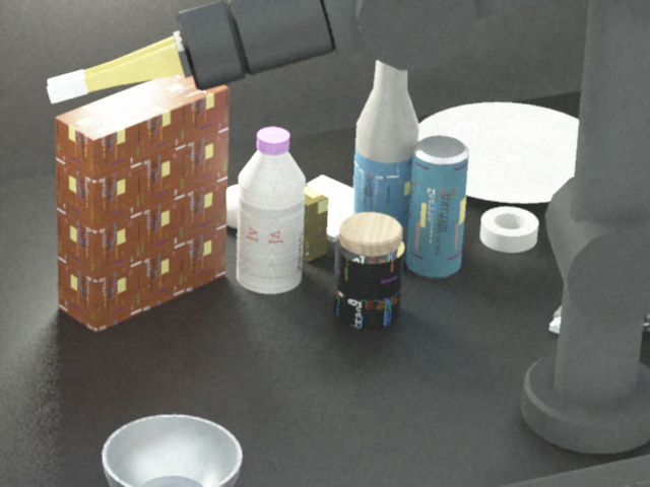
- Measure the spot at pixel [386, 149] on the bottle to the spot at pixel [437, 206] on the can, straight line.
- 0.07 meters
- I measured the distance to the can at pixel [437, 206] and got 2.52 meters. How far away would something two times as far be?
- 5.04 meters
